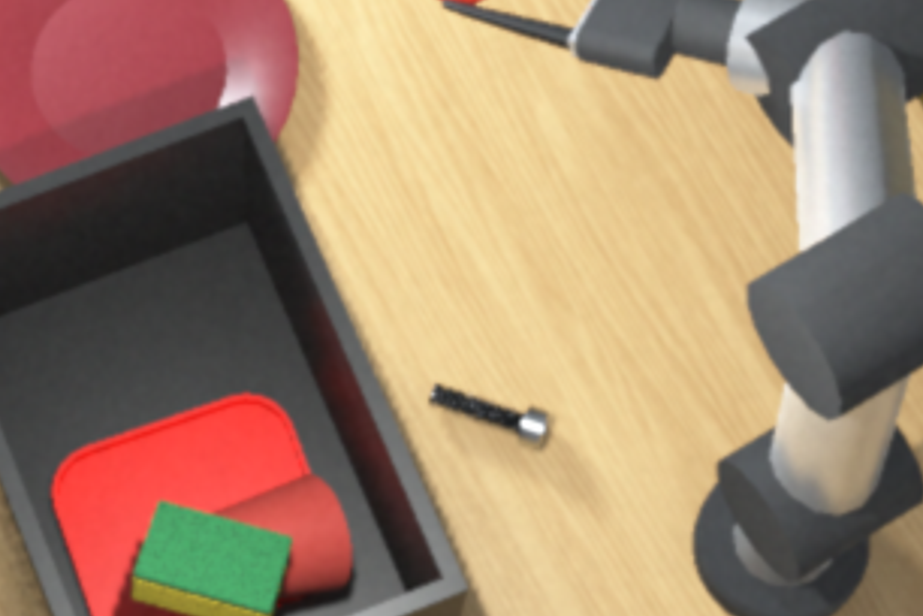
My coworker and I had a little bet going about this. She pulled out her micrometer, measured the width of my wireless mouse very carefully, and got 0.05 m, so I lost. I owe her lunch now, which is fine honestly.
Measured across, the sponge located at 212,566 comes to 0.09 m.
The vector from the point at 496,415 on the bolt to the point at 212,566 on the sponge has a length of 0.29 m.
